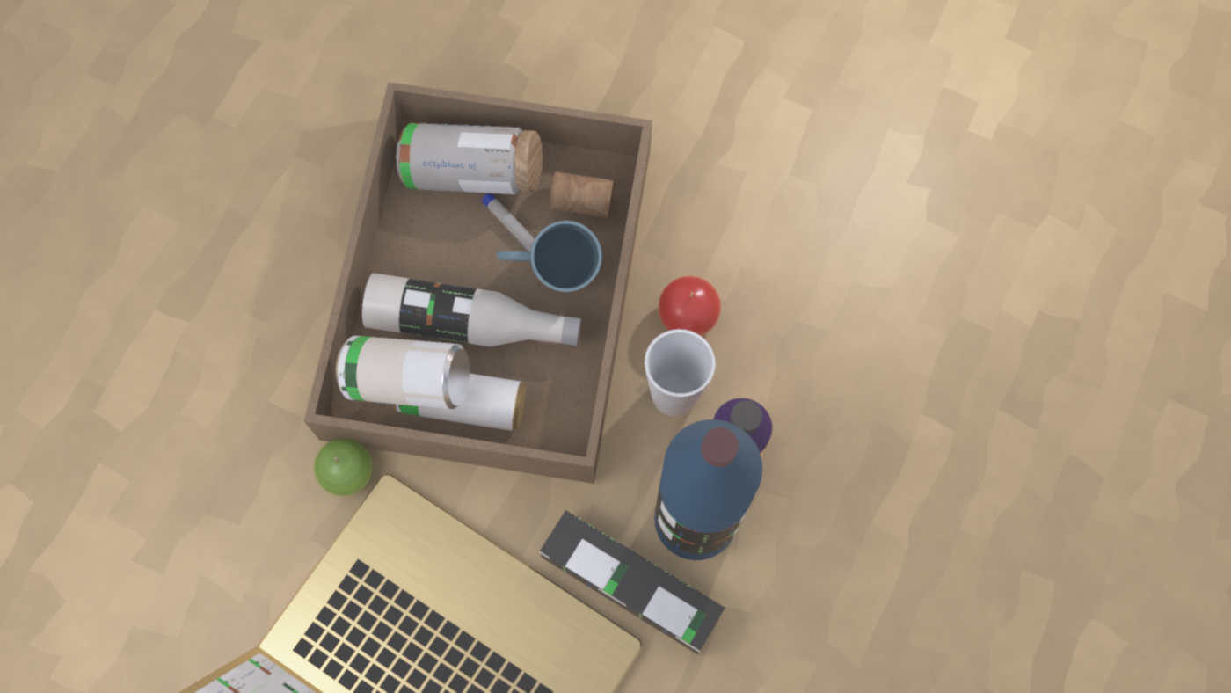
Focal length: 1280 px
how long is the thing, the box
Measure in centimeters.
18.9
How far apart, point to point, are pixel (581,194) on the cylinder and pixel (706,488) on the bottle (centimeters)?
45.5
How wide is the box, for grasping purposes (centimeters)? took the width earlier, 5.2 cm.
5.2
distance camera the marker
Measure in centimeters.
140.3
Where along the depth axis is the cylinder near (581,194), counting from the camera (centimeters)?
138.5
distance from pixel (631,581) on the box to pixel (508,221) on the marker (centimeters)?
41.8
